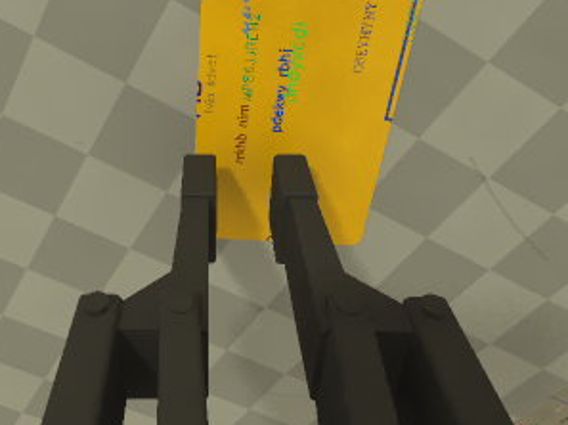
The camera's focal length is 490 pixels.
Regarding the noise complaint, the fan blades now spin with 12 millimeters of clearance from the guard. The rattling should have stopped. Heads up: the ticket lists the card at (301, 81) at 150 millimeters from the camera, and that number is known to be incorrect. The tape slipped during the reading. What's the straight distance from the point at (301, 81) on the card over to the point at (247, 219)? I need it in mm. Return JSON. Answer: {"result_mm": 48}
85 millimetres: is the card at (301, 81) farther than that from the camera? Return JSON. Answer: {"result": true}
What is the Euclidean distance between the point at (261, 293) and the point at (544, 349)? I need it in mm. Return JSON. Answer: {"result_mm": 107}
